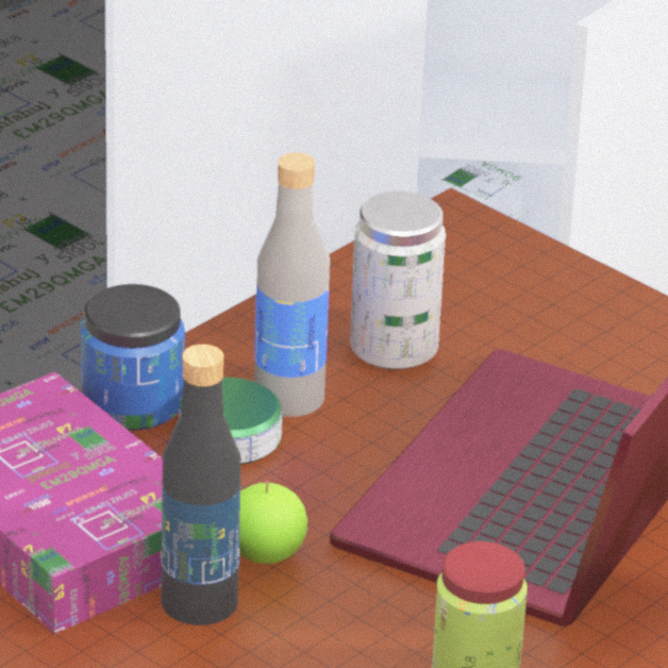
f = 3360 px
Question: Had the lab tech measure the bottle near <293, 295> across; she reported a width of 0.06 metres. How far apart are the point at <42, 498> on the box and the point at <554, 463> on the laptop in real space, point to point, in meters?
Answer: 0.44

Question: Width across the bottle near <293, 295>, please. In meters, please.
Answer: 0.06

